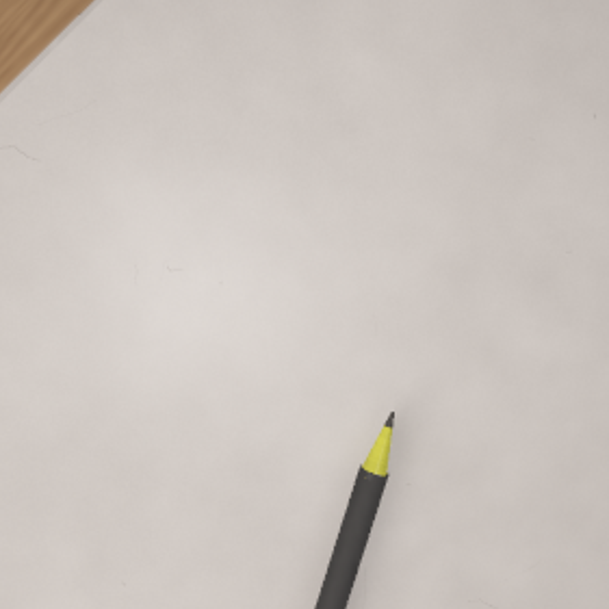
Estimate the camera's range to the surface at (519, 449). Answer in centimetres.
26.2 cm

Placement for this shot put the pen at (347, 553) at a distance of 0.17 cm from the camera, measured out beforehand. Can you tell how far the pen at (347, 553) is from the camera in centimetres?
Roughly 24.4 cm. The 0.17 cm figure must have the wrong number or unit.

